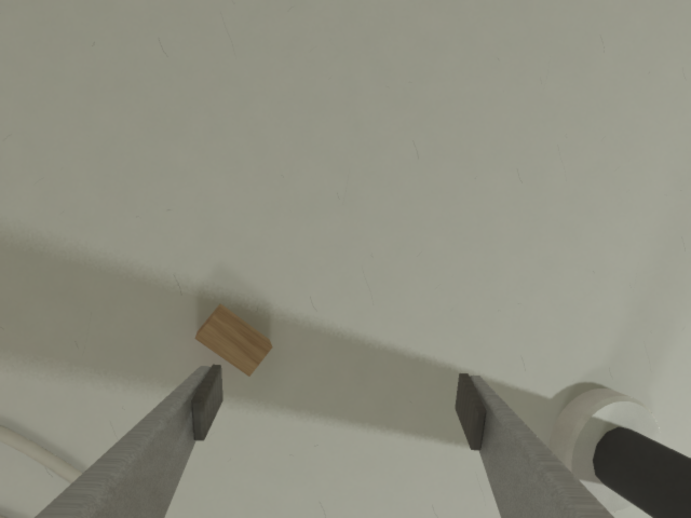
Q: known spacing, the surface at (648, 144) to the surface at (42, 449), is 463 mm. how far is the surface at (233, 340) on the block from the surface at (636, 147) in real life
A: It comes to 334 mm.
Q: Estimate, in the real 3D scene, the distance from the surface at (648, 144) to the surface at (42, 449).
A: The stated value is 463 mm.
